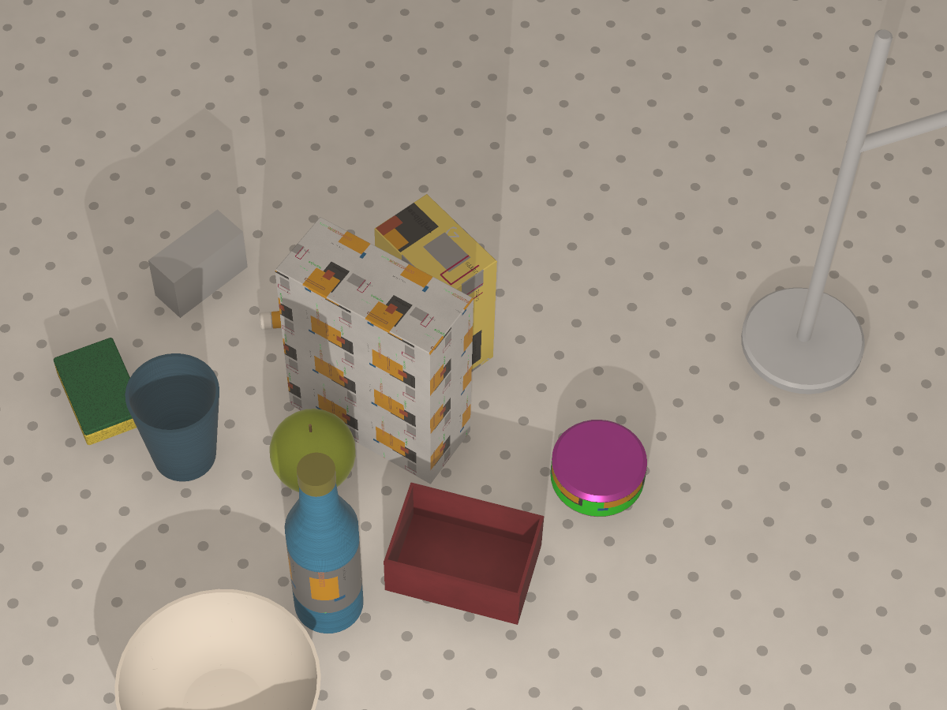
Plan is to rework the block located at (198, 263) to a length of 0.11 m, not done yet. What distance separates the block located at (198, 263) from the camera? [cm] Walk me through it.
Physical span ≈ 10.2 cm
Edges: (155, 295), (241, 231)
Span in the image = sqrt((241 - 155)^2 + (295 - 231)^2) = 107 px
Focal length ≈ 2080 px
Distance from the camera = focal length * physical span / span in the image = 2080 * 10.2 / 107 = 198.3 cm
